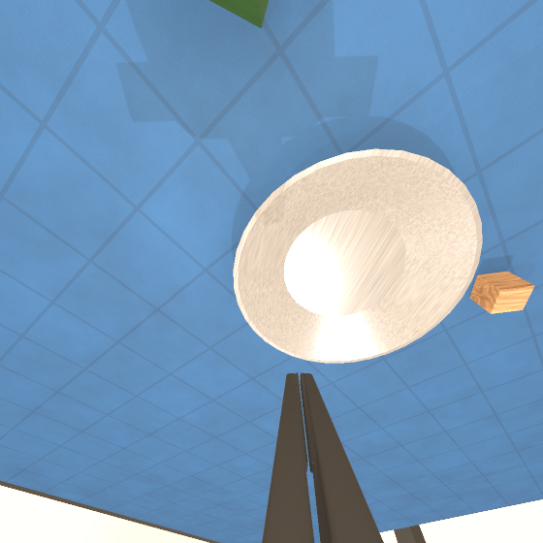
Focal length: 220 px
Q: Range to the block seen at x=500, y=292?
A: 15.3 centimeters
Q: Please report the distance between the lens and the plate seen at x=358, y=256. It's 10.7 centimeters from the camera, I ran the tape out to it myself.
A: 10.7 centimeters
